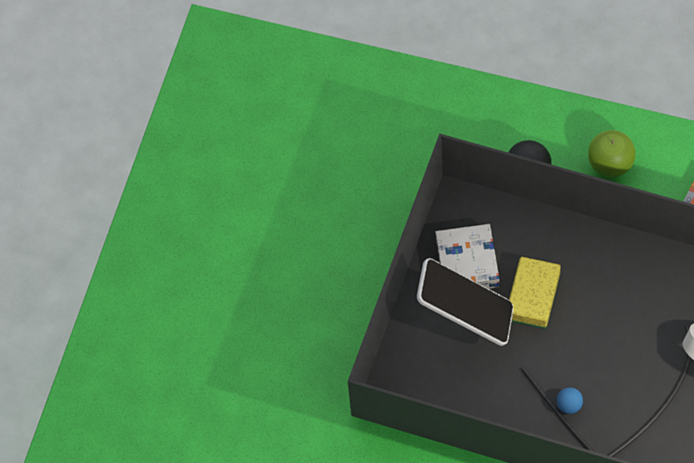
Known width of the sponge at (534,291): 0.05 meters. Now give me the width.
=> 0.05 meters
